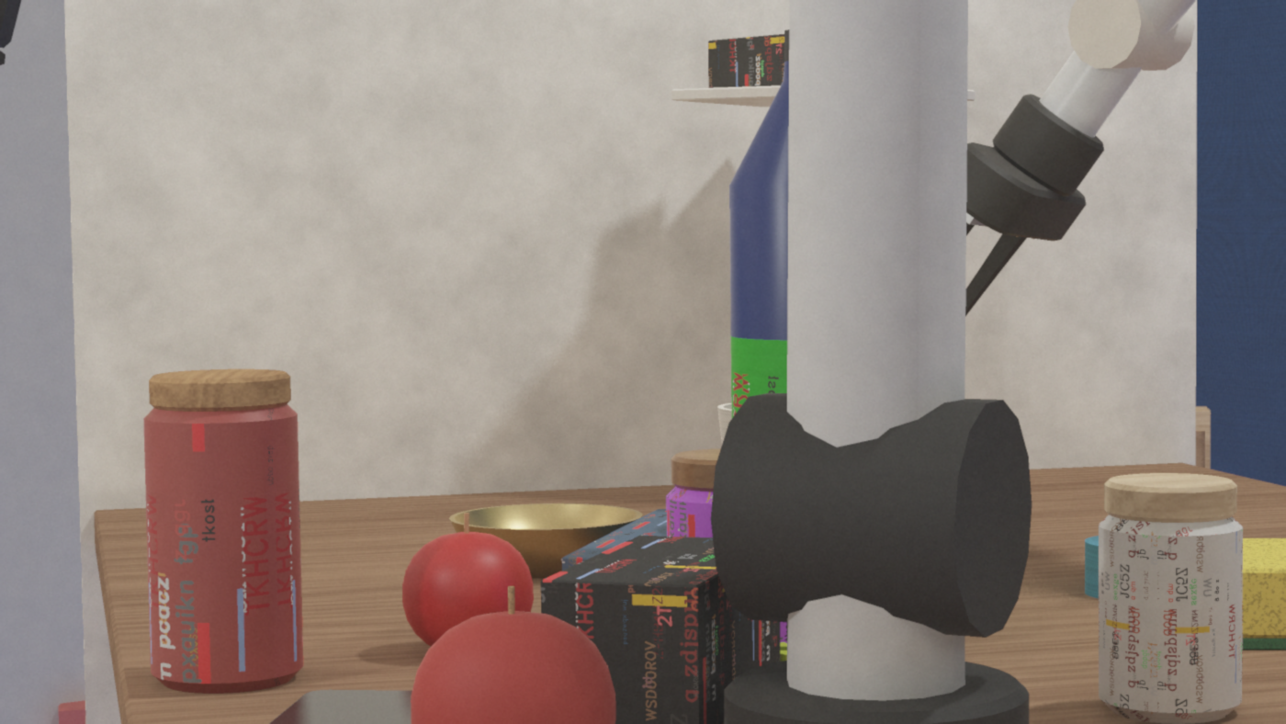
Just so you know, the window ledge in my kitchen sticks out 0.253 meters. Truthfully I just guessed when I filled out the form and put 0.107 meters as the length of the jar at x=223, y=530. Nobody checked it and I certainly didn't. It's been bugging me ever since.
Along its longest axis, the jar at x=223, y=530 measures 0.15 meters.
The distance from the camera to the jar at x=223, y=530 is 1.11 meters.
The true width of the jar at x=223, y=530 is 0.07 meters.
